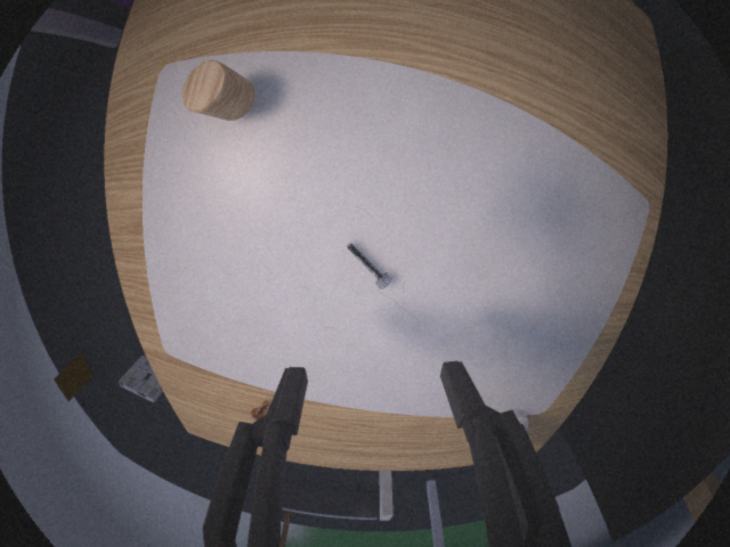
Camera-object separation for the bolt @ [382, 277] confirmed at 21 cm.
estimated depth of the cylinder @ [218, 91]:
11.8 cm
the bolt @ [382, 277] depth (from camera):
21 cm
